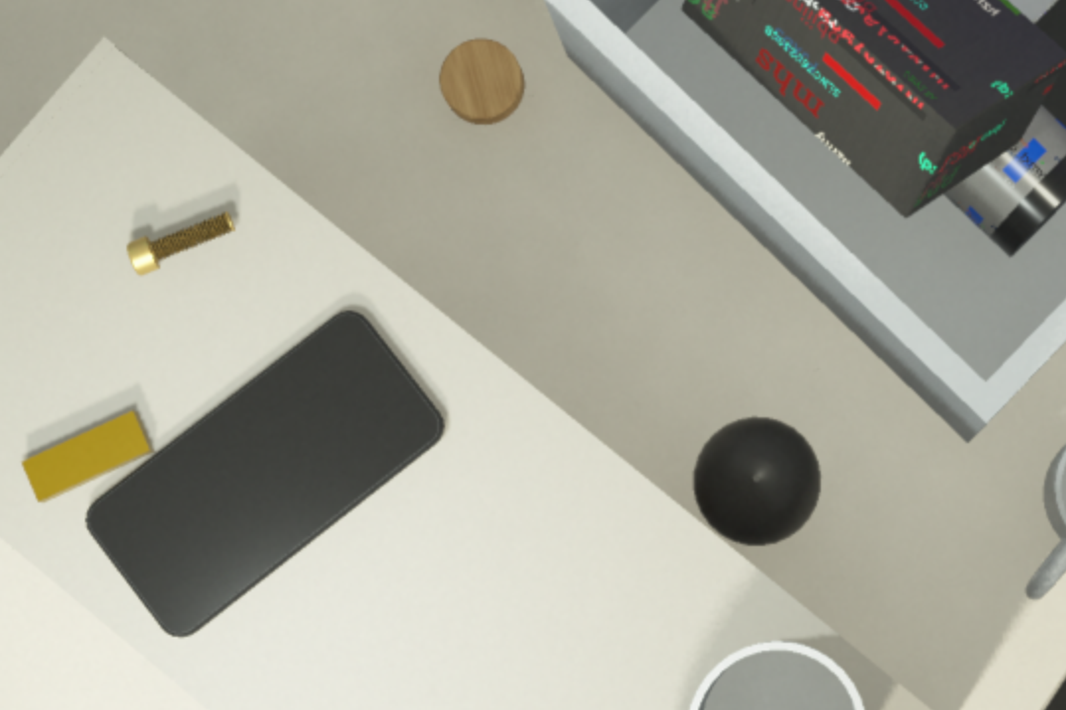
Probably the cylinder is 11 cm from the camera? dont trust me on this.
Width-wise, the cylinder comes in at 4 cm.
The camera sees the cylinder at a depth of 165 cm.
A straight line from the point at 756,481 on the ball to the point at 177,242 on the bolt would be 36 cm long.
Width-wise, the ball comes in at 6 cm.
